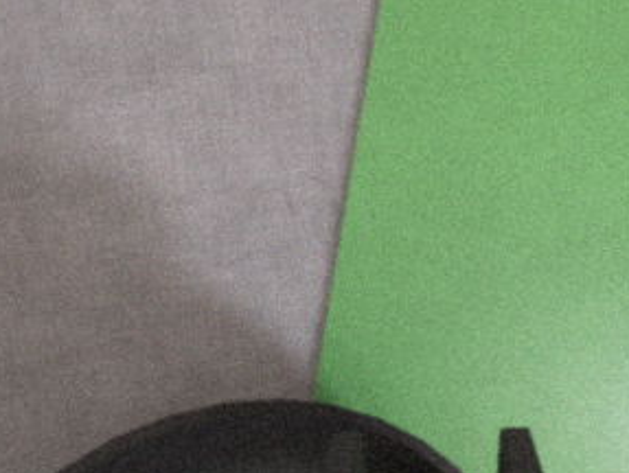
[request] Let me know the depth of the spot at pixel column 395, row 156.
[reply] 0.182 m
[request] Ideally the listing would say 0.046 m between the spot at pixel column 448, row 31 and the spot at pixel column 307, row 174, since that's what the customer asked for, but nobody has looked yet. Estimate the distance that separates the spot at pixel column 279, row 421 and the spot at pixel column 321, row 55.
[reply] 0.113 m
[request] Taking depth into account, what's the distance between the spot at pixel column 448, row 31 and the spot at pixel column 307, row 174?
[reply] 0.068 m
